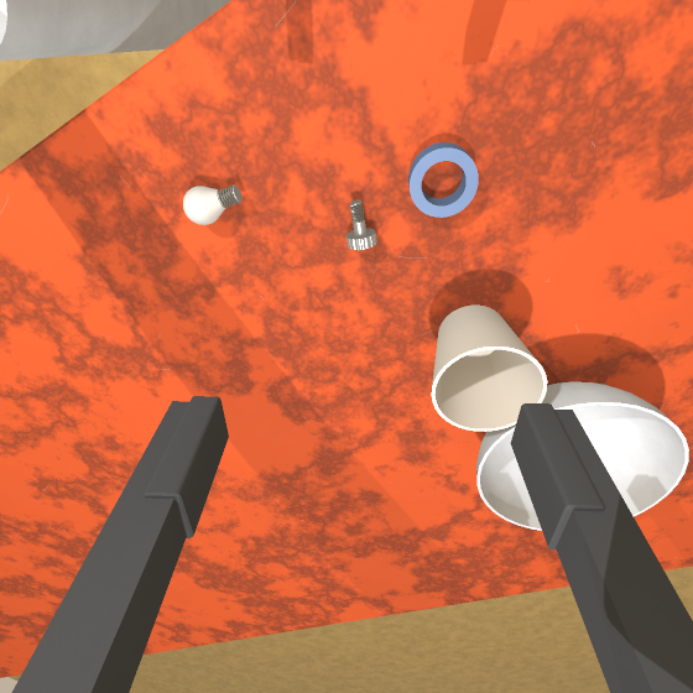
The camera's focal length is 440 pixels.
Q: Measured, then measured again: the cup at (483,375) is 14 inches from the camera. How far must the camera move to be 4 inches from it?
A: 10 inches
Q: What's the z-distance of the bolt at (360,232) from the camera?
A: 11.9 inches
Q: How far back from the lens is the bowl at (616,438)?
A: 15.5 inches
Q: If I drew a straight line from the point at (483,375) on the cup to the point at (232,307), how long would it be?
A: 8.3 inches
